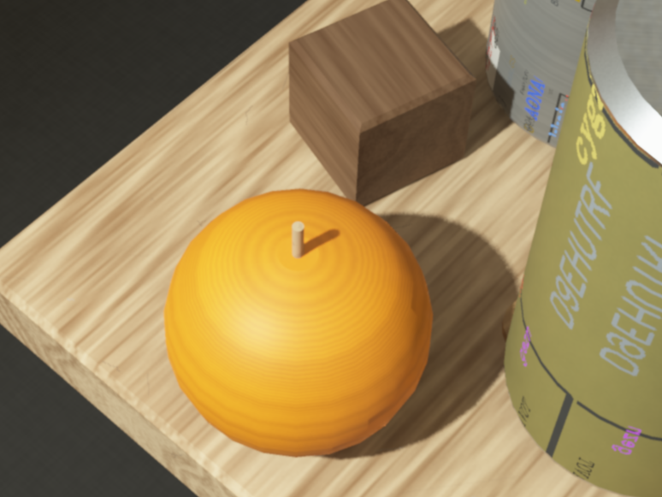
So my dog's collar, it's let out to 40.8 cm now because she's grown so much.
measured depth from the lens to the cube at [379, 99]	33.7 cm
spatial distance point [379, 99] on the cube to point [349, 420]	9 cm
